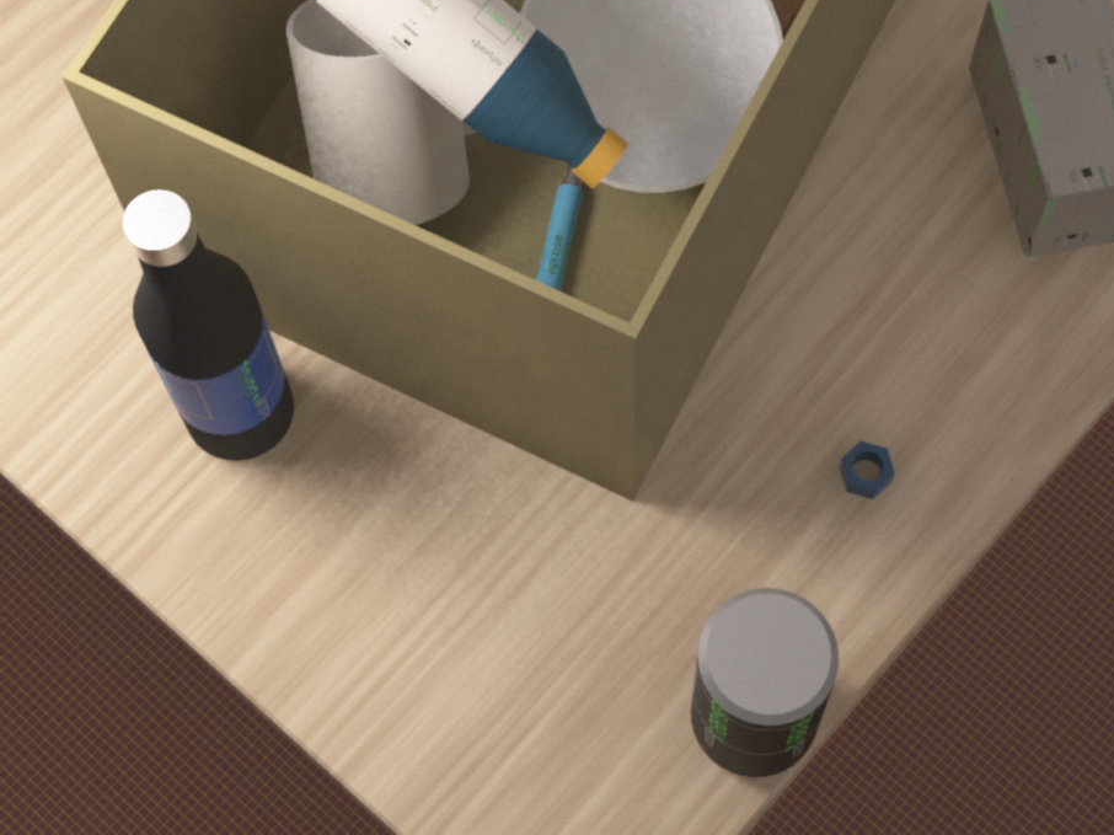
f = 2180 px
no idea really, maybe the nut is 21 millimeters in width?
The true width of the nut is 29 millimeters.
